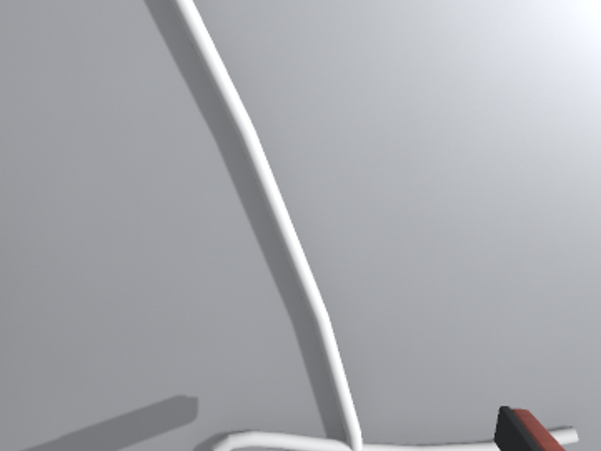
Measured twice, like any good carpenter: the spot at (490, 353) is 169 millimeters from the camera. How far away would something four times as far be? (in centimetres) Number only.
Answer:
67.6
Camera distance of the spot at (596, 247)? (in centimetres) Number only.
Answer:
16.2
